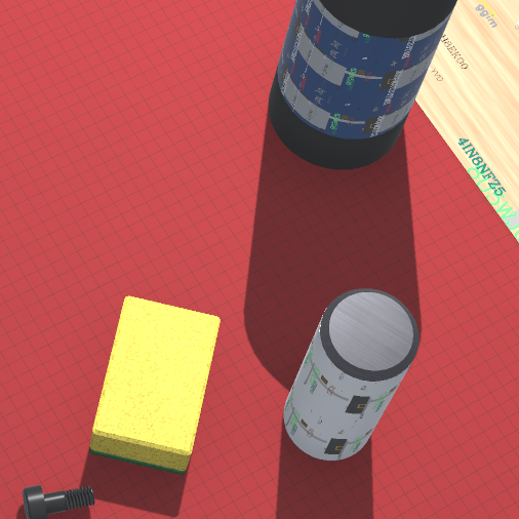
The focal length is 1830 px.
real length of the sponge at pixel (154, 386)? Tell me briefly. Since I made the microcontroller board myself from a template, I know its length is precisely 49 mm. around 93 mm
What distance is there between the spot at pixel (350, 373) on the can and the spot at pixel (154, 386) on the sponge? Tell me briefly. It comes to 136 mm.
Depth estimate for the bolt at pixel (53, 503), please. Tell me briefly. 1025 mm from the camera.
